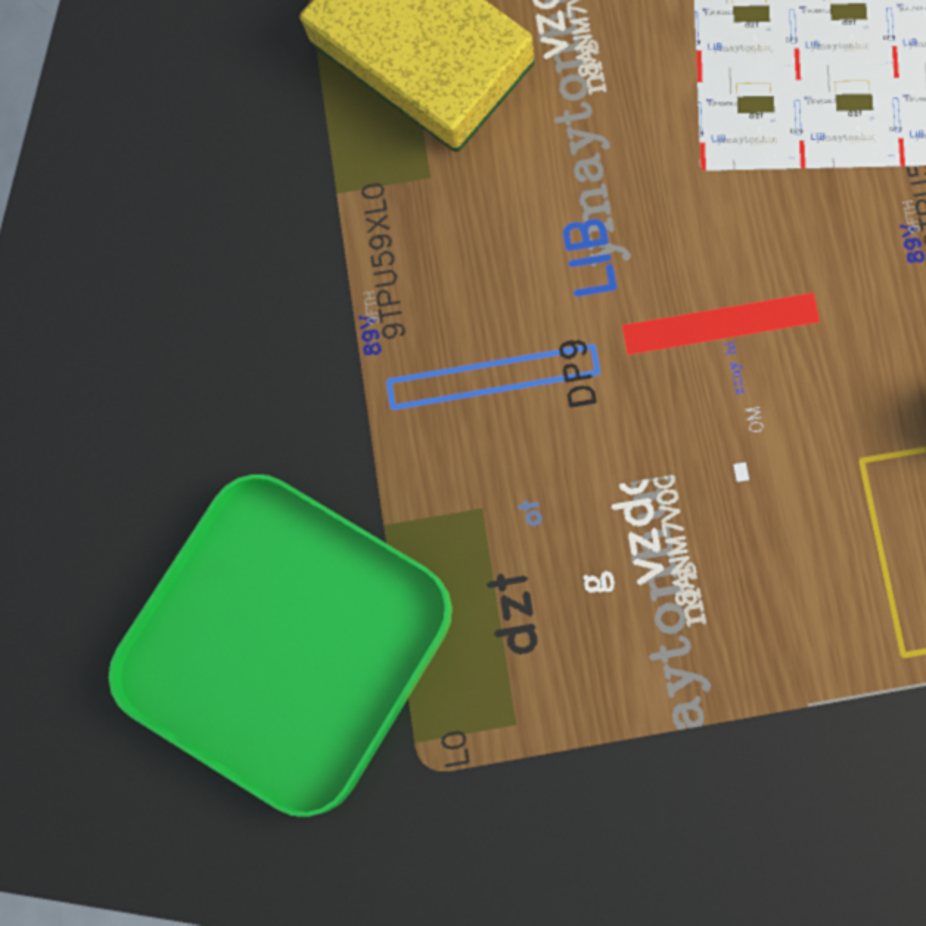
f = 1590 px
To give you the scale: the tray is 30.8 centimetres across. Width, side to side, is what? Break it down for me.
Real size = 30.8 cm (your figure)
No estimate is needed, so the answer is 30.8 cm.
